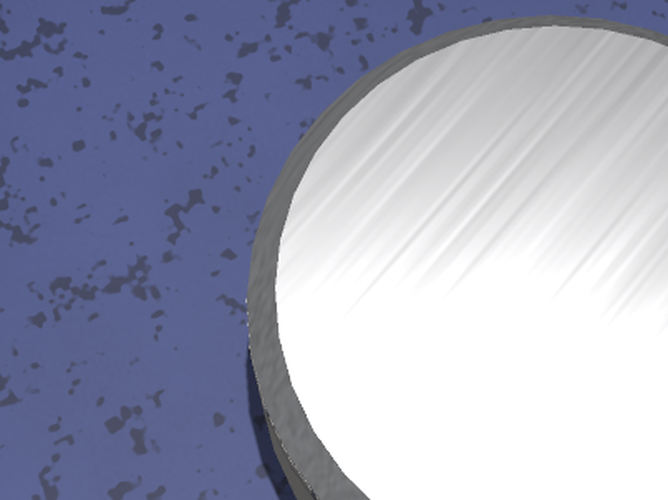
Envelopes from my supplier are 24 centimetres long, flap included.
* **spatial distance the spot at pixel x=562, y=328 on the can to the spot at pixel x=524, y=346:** 0.6 centimetres.
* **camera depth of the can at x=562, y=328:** 19.6 centimetres.
